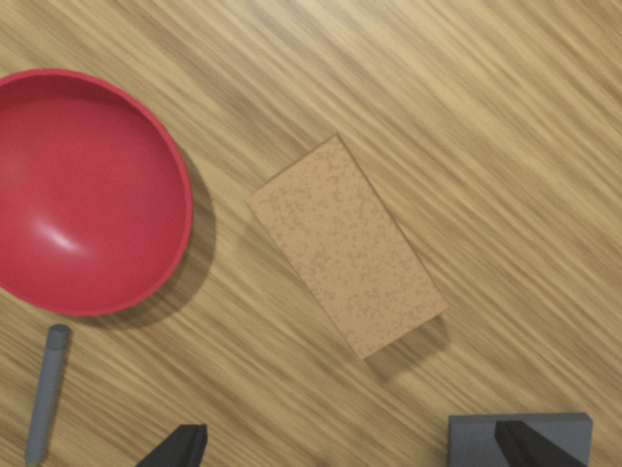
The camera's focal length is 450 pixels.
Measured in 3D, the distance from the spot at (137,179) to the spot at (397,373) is 0.208 m.
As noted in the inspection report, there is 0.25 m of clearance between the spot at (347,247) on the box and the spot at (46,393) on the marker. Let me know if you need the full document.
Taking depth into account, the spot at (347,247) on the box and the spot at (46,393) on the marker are 0.25 m apart.
